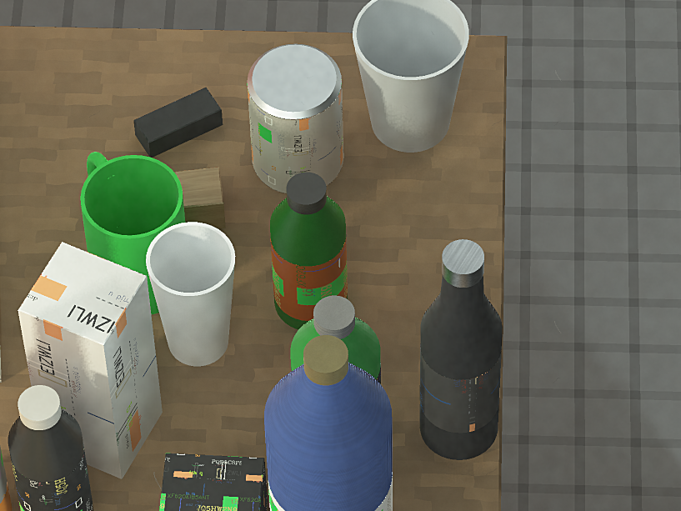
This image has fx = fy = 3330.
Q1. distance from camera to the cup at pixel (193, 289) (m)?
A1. approximately 2.58 m

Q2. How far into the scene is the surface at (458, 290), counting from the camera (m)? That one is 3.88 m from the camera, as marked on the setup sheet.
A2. 3.88 m

